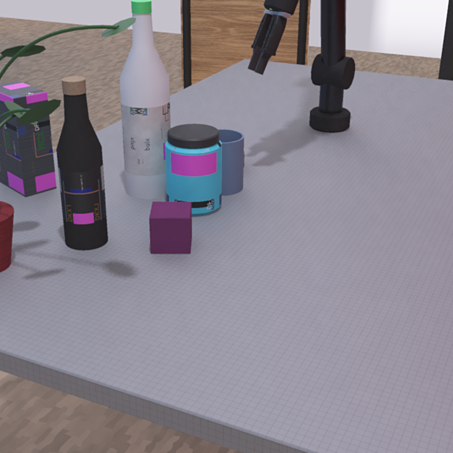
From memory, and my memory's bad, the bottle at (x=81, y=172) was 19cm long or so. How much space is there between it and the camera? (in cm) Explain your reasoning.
True size ≈ 23.6 cm
Edges: (73, 76), (86, 250)
Size in pixels = √((86 - 73)² + (250 - 76)²) = 174 px
Focal length ≈ 730 px
Distance = focal length · true size / size in pixels = 730 · 23.6 / 174 = 99.0 cm
